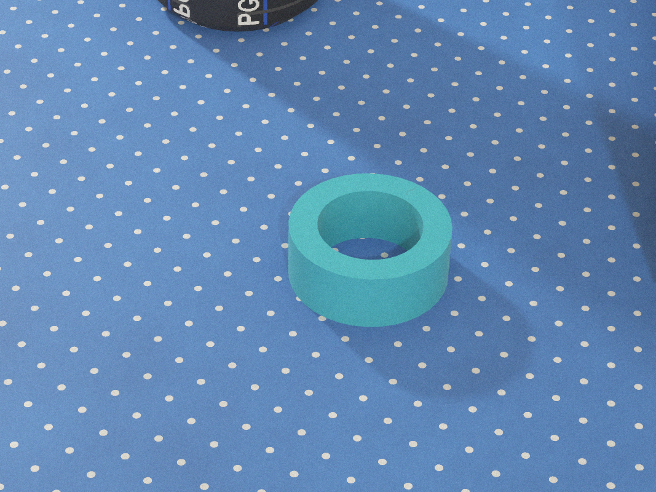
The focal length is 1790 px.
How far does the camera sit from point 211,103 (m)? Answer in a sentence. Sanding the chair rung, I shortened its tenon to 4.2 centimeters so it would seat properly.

The camera is 0.615m from point 211,103.

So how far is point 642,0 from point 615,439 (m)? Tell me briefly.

Looks like 0.226m.

